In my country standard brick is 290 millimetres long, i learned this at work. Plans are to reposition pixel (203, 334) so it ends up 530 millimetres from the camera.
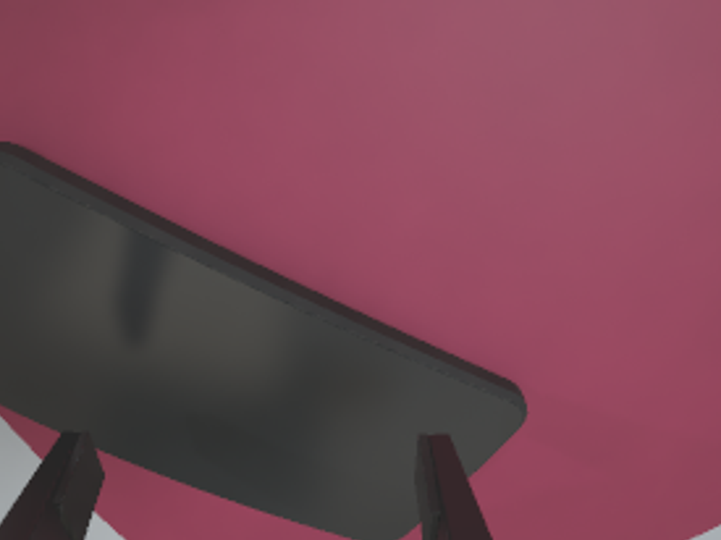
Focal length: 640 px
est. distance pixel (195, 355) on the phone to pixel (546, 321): 84 millimetres.
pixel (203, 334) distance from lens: 136 millimetres.
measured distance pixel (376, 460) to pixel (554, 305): 60 millimetres.
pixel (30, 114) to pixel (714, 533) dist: 282 millimetres.
